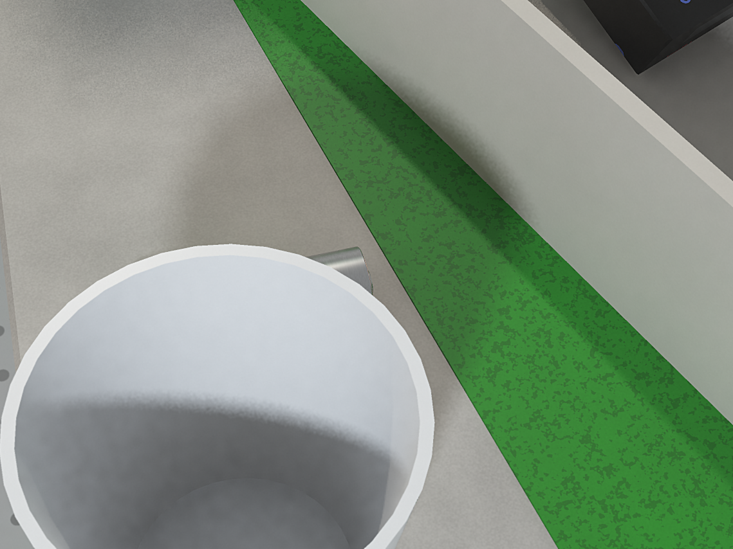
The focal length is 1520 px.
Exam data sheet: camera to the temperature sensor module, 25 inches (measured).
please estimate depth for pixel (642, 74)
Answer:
18.8 inches
